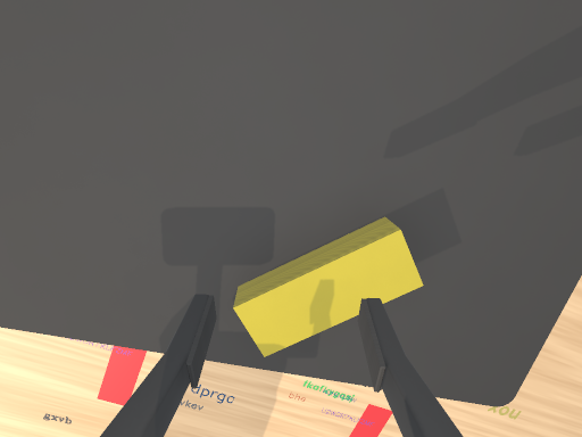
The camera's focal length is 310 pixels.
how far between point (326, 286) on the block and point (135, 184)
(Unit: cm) ~13.5 cm
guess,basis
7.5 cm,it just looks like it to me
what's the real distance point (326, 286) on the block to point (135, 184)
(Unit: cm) It comes to 13.5 cm.
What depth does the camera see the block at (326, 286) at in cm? 19 cm or so.
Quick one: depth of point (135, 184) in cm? 19.3 cm from the camera.
